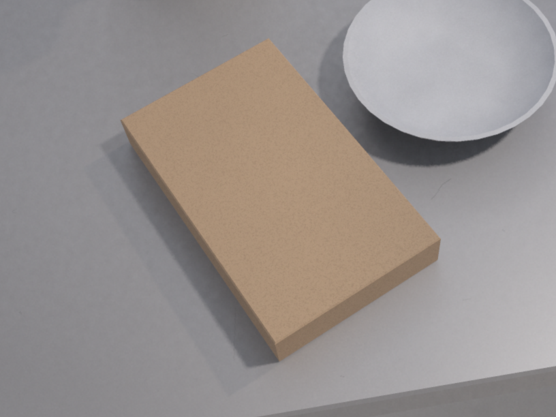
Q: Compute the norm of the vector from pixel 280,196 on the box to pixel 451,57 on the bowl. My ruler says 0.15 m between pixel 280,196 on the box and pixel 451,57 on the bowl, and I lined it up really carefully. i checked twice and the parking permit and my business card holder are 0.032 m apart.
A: 0.15 m.
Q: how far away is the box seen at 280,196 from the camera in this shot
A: About 0.475 m.
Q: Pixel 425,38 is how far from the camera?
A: About 0.549 m.
